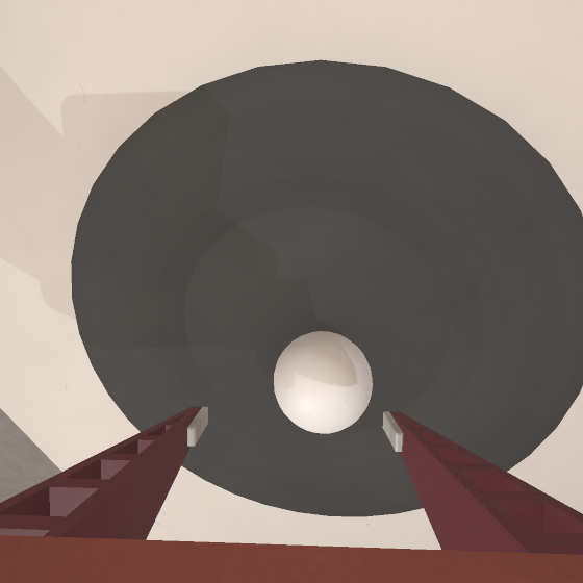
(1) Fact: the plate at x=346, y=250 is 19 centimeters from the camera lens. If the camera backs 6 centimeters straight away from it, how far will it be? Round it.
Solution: 25 centimeters
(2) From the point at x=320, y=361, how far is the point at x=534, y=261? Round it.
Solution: 12 centimeters
